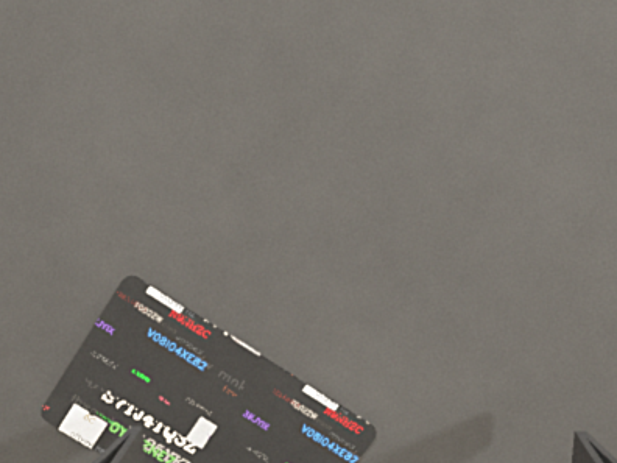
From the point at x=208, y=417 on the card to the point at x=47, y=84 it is 4.1 in.
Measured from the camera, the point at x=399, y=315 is 5.8 in away.
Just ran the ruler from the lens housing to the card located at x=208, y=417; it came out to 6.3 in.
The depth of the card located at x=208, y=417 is 6.3 in.
